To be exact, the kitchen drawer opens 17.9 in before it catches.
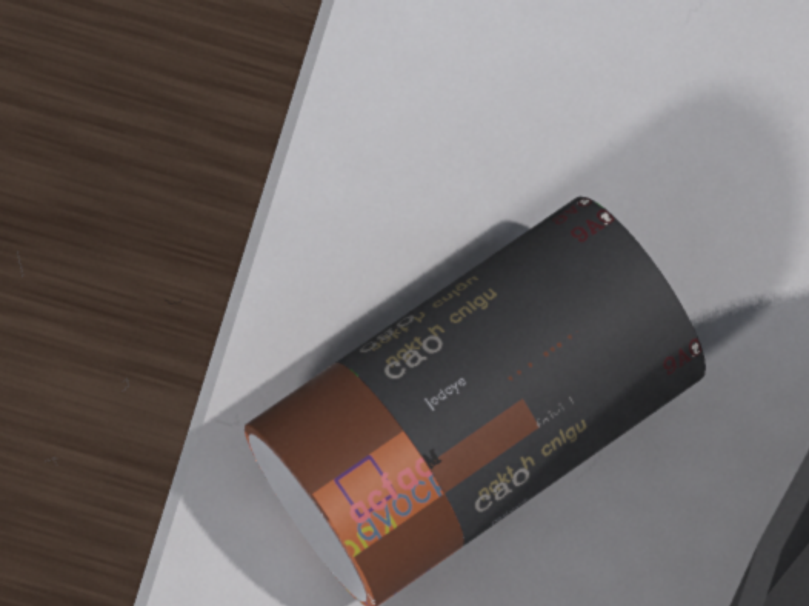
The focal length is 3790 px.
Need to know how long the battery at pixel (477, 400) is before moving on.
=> Around 2.6 in, longest side.
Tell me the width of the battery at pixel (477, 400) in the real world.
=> Around 1.3 in across.
